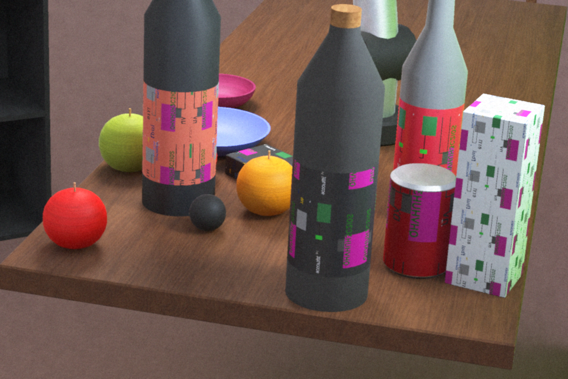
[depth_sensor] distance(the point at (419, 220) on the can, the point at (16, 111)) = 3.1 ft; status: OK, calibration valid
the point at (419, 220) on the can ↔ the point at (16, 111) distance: 3.1 ft
